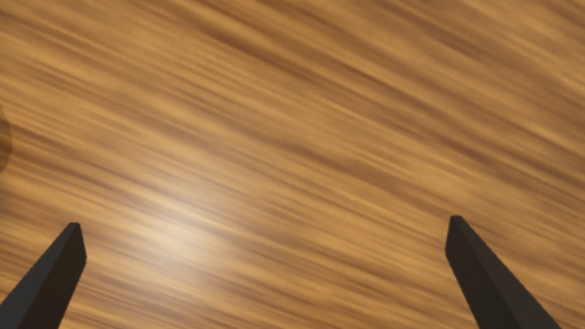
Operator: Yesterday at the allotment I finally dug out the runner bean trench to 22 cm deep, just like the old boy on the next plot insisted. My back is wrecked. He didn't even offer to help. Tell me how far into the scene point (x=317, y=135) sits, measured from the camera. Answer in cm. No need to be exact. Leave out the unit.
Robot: 23
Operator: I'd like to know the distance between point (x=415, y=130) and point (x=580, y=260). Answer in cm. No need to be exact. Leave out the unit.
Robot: 11
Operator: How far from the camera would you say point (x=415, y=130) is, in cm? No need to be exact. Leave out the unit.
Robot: 23
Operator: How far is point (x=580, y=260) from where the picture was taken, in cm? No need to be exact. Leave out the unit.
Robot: 26
